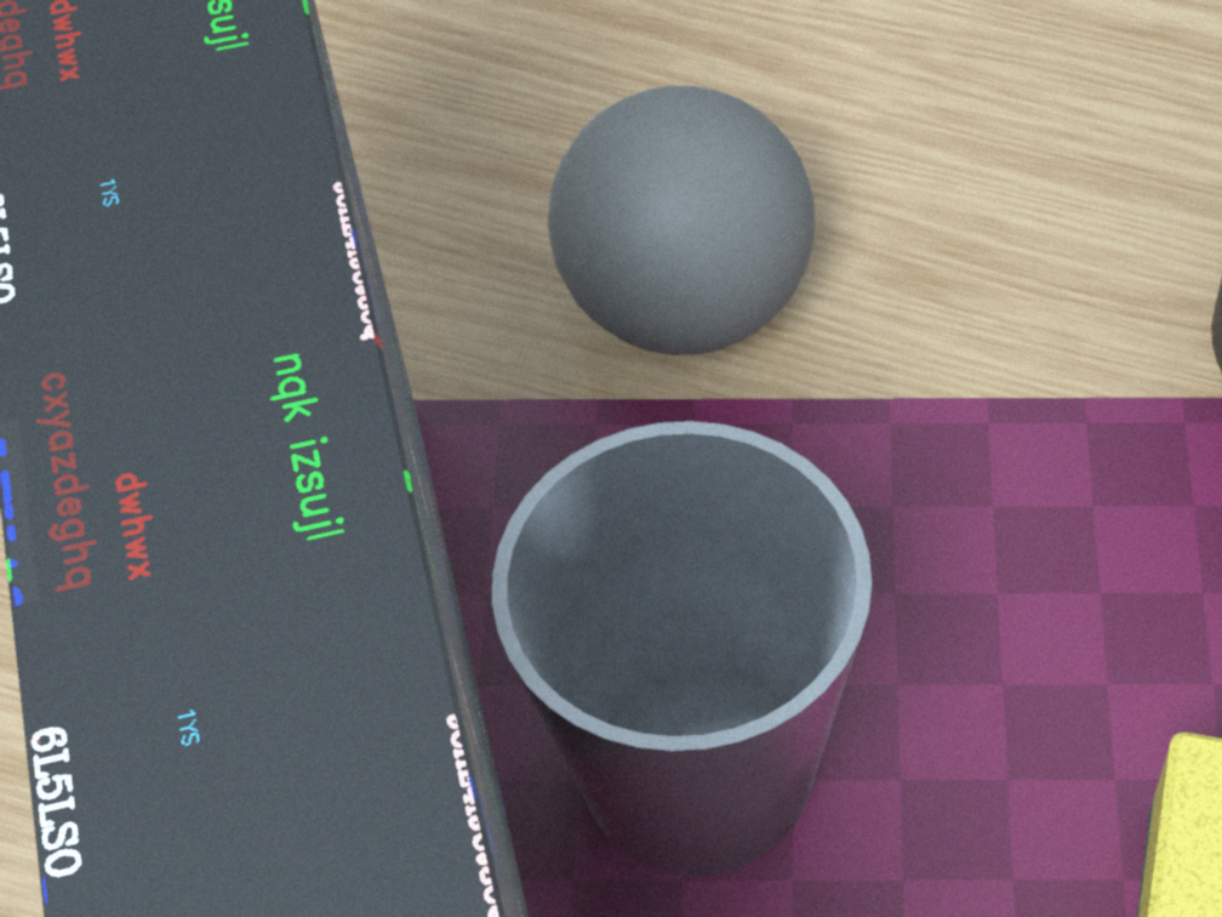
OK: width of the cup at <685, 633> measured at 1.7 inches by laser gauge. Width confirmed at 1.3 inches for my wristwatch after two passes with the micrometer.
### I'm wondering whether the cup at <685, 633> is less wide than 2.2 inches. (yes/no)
yes

